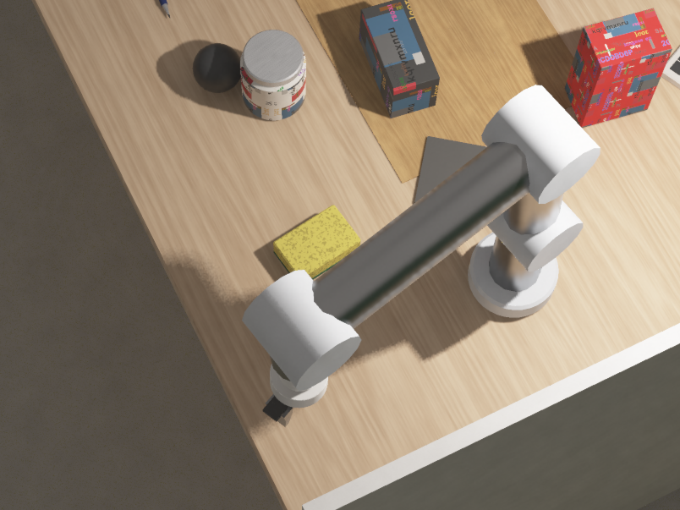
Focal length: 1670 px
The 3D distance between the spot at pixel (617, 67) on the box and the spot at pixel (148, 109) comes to 0.62 m.
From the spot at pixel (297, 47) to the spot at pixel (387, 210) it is 0.24 m.
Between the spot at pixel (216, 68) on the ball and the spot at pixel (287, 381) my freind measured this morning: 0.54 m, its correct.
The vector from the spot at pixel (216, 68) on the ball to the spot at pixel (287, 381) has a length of 0.54 m.
